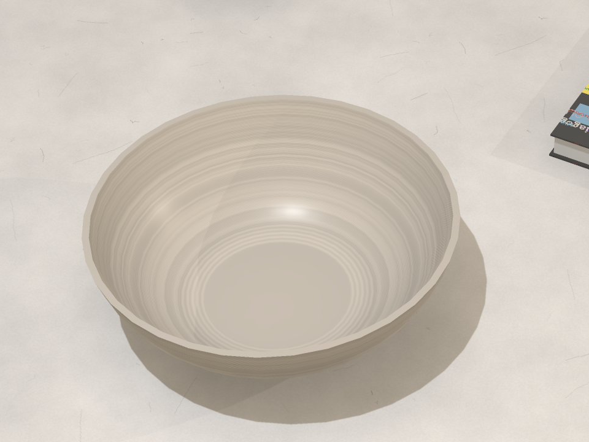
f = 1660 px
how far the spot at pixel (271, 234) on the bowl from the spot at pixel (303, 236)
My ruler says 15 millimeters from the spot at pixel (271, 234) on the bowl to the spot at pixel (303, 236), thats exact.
15 millimeters

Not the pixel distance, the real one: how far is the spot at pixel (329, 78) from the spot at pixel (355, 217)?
~119 millimeters

